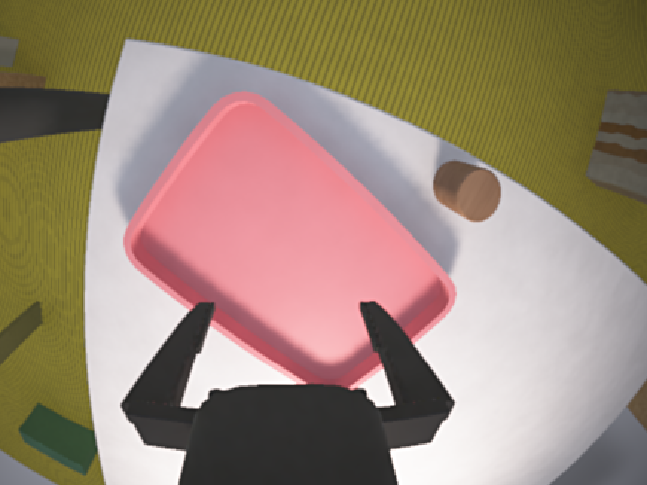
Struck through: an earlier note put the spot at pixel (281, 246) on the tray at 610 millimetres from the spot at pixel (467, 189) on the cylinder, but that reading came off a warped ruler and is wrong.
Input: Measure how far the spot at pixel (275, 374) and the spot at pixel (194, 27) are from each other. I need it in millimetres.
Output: approximately 1215 millimeters
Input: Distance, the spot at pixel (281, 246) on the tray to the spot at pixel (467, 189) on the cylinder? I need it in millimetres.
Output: approximately 165 millimeters
